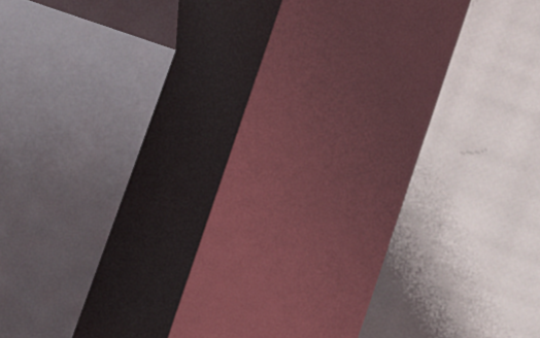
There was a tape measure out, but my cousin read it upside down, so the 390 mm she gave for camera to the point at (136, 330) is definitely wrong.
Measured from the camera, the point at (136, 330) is 315 mm away.
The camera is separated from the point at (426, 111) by 151 mm.
